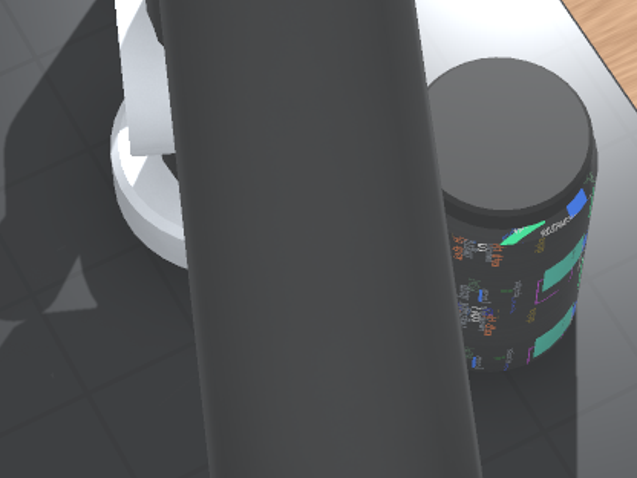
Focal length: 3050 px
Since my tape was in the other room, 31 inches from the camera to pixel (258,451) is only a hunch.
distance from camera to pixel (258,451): 27.4 inches
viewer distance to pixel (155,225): 54.3 inches
